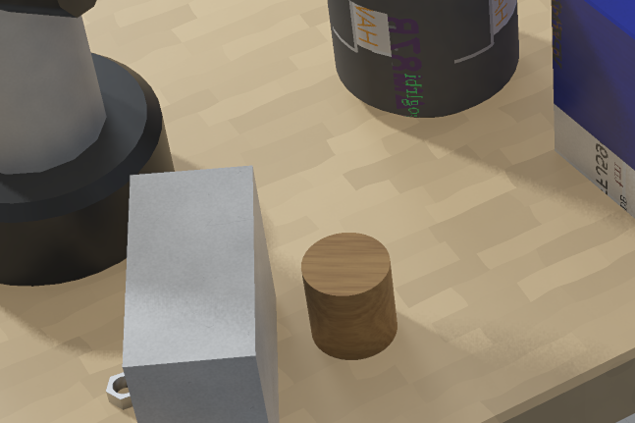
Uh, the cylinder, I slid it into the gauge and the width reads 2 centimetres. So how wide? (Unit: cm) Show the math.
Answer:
Physical size = 2.0 cm (your figure)
So the width is 2.0 cm.
